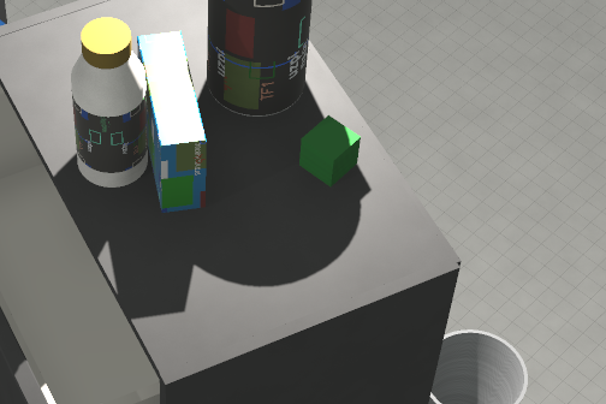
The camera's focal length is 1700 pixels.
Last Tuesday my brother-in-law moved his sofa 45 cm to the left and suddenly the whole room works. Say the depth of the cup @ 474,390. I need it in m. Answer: 1.458 m
